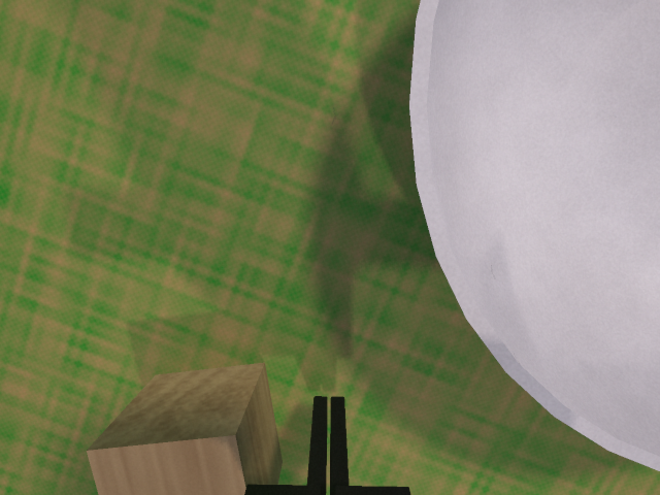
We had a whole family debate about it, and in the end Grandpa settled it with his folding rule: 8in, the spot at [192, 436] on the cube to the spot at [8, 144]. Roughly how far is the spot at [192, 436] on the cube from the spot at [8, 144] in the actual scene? 8in
